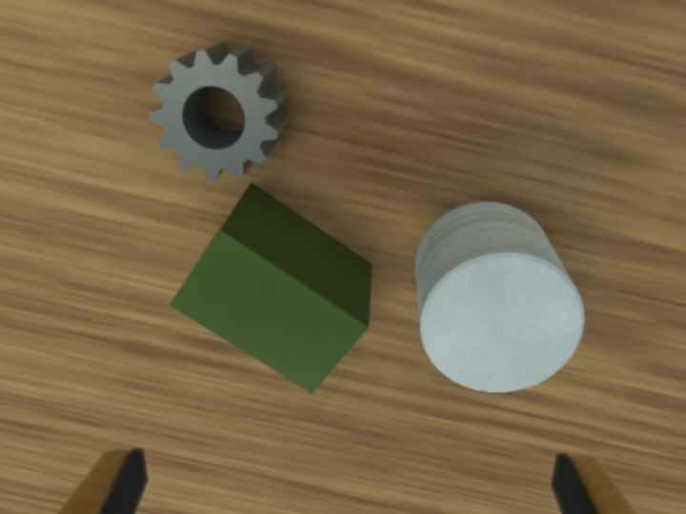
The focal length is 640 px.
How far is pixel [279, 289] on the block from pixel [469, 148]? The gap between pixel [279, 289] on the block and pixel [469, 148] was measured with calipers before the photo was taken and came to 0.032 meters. It comes to 0.032 meters.
